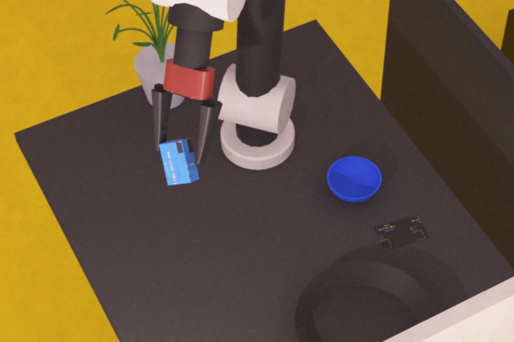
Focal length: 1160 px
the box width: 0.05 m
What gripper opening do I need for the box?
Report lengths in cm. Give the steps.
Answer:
Physical span = 5.0 cm (as stated)
No estimate is needed, so the answer is 5.0 cm.
